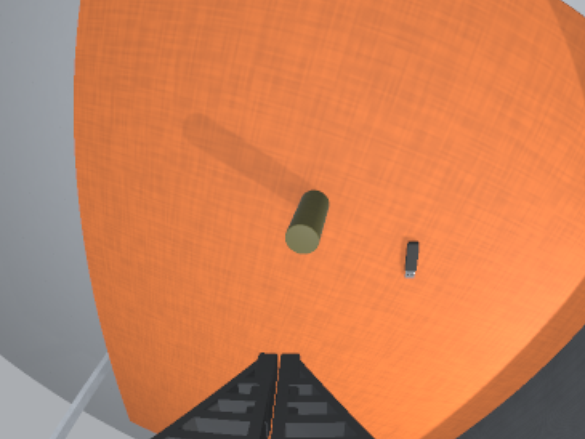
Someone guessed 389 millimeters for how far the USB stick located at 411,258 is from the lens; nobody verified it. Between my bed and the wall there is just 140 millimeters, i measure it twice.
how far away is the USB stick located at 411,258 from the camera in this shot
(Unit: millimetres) 397 millimeters
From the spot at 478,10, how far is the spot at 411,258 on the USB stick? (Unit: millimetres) 291 millimeters
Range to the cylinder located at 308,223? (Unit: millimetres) 325 millimeters
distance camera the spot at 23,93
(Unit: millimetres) 1368 millimeters
